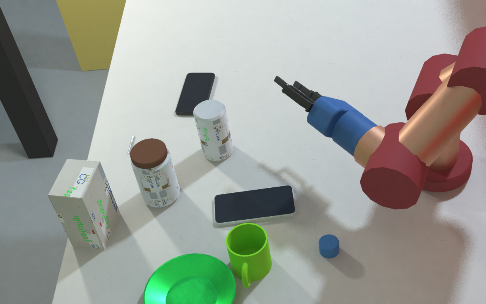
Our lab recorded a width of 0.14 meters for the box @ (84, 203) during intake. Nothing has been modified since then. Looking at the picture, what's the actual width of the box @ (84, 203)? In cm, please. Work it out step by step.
Real span ~ 14.0 cm (given)
There's nothing to calculate: the width is 14.0 cm.
